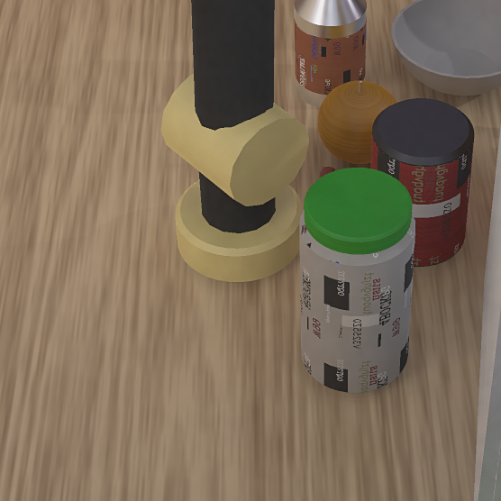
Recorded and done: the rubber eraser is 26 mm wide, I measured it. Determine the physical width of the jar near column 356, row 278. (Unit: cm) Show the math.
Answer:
Distance ≈ 93.5 cm
Opposite edges: (300, 280), (412, 280)
Size in the image = 412 − 300 = 112 px
Focal length ≈ 1440 px
Physical size = distance × size in the image ÷ focal length = 93.5 × 112 ÷ 1440 = 7.3 cm
